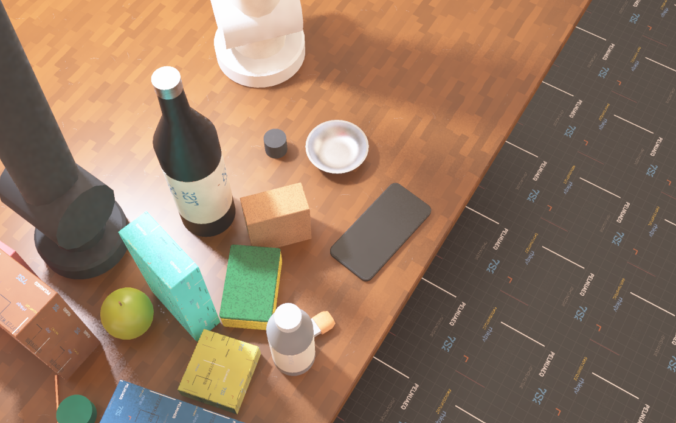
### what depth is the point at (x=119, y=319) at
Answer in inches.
36.4in

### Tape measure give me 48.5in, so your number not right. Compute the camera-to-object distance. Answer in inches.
48.5in

